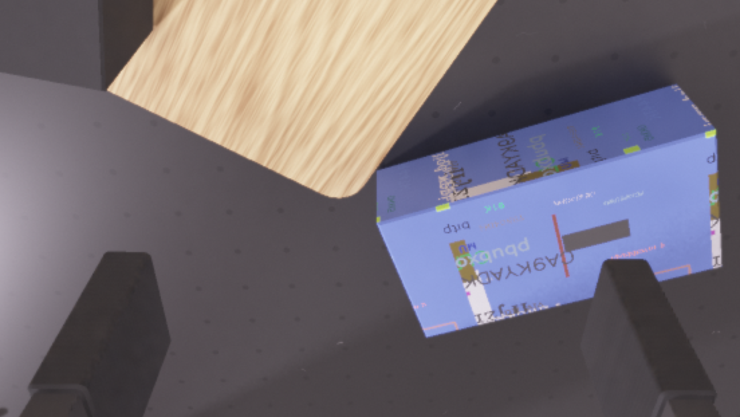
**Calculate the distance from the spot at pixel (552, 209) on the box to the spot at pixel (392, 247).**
~5.6 cm.

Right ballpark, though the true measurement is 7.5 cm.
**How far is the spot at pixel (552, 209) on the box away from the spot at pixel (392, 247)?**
7.5 cm.

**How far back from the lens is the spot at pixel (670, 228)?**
~29.3 cm.

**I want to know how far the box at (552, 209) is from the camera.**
~28.7 cm.

